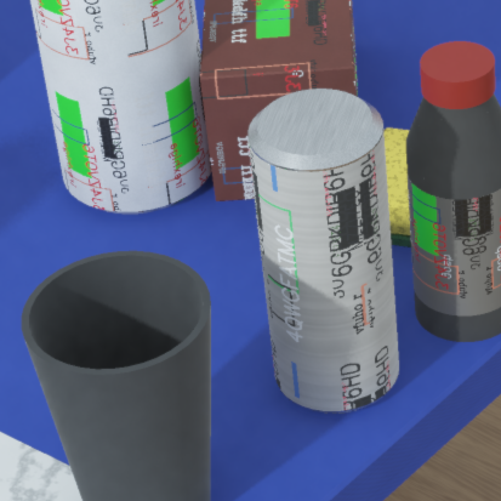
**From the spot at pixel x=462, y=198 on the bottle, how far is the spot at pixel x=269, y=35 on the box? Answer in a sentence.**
The vector from the spot at pixel x=462, y=198 on the bottle to the spot at pixel x=269, y=35 on the box has a length of 16.6 centimetres.

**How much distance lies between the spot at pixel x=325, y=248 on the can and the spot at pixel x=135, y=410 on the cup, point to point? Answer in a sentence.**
Measured in 3D, the distance from the spot at pixel x=325, y=248 on the can to the spot at pixel x=135, y=410 on the cup is 10.5 centimetres.

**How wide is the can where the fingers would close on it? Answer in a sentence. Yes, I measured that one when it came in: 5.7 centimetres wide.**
In reality, the can is 5.7 centimetres wide.

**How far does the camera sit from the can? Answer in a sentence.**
The can has a depth from the camera of 88.8 centimetres.

